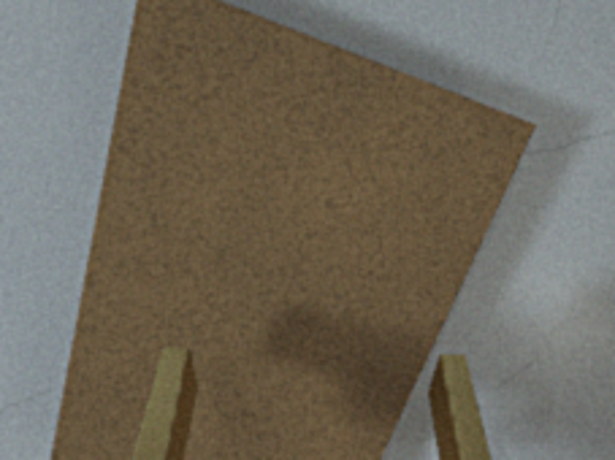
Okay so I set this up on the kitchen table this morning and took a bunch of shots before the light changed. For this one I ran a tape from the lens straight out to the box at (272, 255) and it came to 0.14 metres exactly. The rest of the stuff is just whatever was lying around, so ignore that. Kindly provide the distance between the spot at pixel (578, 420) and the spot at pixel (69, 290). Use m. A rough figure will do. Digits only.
0.19

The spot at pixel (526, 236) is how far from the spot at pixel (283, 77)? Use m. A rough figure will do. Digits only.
0.09

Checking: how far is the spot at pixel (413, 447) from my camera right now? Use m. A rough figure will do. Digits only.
0.19

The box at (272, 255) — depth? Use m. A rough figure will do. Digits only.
0.14

